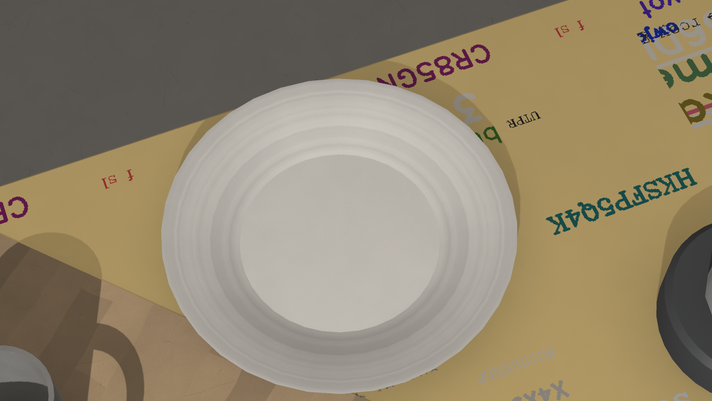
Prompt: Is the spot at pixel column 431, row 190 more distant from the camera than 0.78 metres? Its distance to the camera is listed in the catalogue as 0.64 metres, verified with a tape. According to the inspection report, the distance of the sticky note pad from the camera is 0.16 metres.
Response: No

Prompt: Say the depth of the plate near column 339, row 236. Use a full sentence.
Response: Seen from the camera, the plate near column 339, row 236 lies at a depth of 0.63 metres.

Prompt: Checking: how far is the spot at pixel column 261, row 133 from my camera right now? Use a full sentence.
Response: Measured from the camera, the spot at pixel column 261, row 133 is 0.65 metres away.

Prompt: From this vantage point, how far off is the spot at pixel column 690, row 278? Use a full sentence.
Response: Measured from the camera, the spot at pixel column 690, row 278 is 0.59 metres away.

